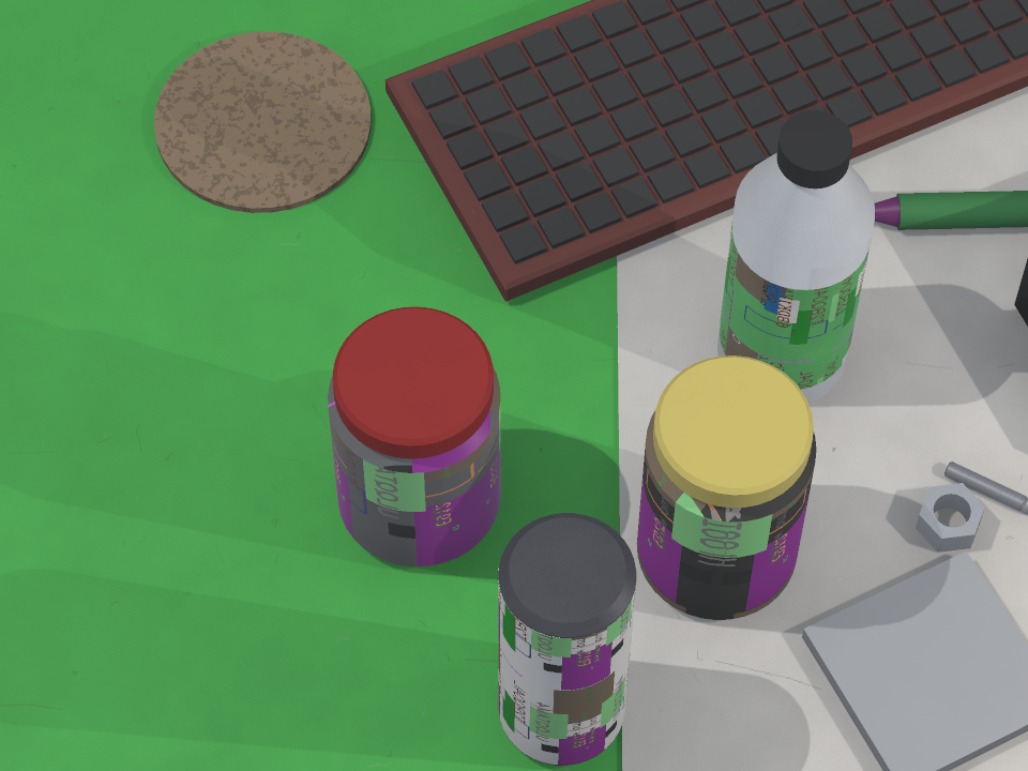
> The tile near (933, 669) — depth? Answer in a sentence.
The distance from the camera to the tile near (933, 669) is 125.1 cm.
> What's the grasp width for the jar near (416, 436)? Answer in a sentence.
For the jar near (416, 436), the width is 6.9 cm.
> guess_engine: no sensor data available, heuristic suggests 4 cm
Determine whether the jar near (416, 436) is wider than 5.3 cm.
Yes
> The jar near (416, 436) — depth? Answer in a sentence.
The range from the camera to the jar near (416, 436) is 118.2 cm.
